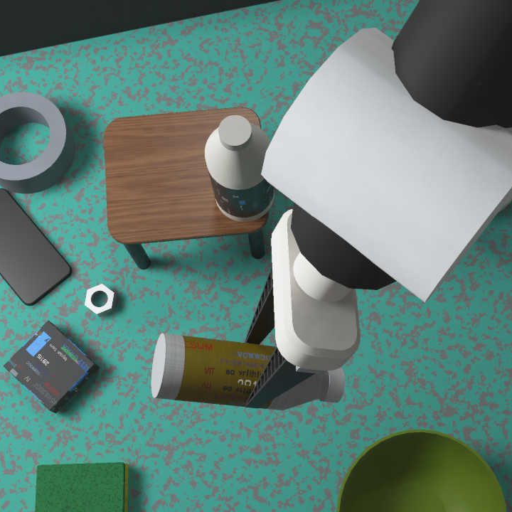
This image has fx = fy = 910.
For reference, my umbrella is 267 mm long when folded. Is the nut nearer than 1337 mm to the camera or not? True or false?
true
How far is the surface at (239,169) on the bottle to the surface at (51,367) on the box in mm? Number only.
361
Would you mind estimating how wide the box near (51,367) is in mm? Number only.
82
